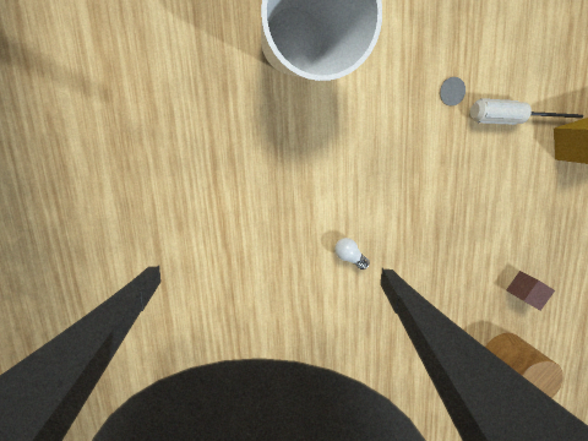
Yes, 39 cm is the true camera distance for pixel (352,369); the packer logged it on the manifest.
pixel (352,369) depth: 39 cm
